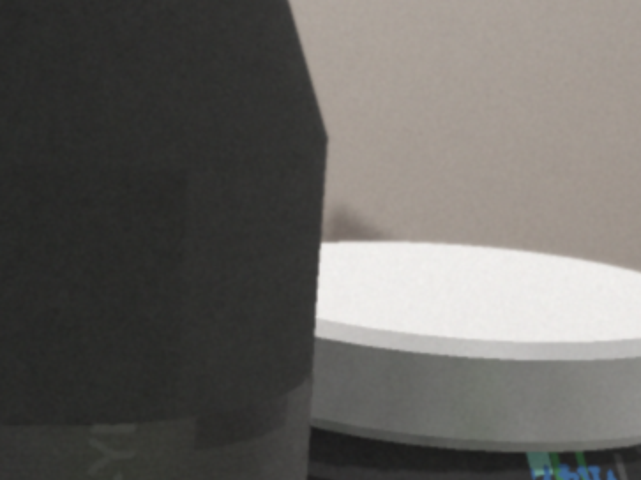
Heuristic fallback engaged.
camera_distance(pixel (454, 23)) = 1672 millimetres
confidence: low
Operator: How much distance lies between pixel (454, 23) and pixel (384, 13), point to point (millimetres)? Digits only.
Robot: 103
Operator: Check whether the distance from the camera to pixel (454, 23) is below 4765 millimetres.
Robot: yes
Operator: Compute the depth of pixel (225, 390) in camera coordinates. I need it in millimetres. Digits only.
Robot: 194
